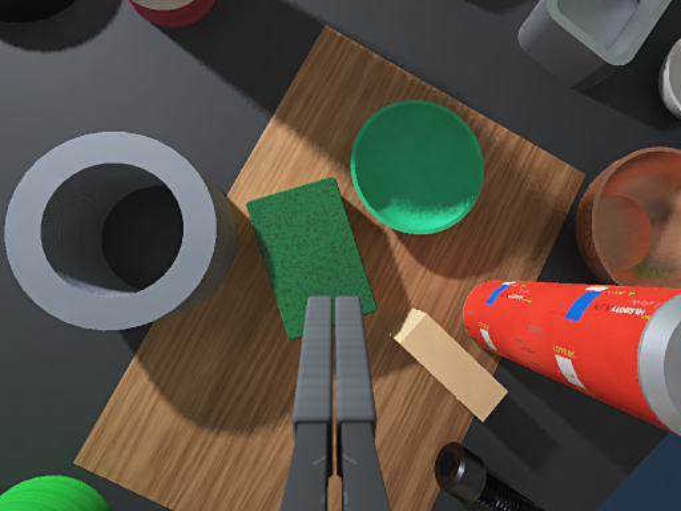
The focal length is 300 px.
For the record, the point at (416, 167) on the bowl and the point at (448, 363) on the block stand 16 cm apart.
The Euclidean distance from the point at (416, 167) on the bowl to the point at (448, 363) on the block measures 16 cm.
